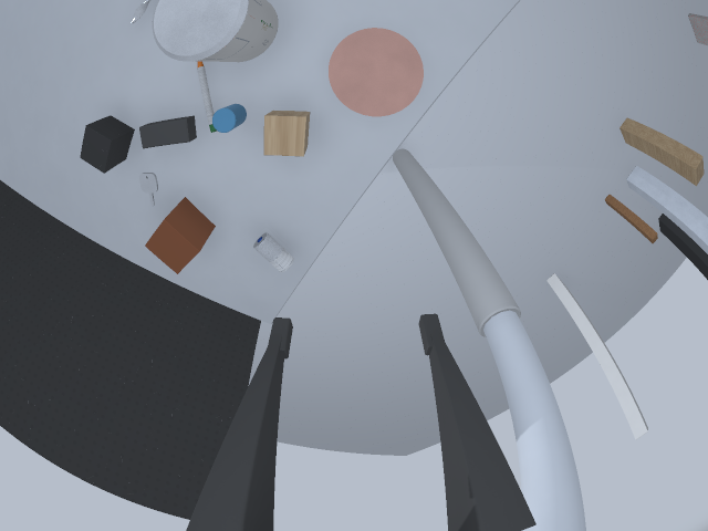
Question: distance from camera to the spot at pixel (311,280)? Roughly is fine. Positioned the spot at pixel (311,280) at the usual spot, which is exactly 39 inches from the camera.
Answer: 39 inches

